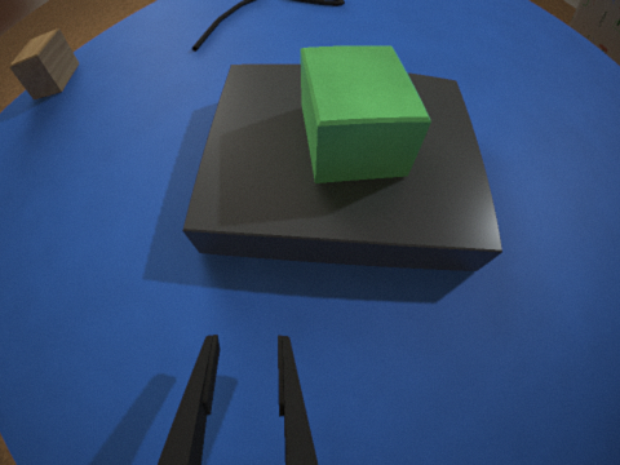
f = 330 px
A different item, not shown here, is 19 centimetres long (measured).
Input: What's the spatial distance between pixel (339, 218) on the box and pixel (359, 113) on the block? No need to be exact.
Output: 5 centimetres
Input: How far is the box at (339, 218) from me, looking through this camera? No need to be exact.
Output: 14 centimetres from the camera.
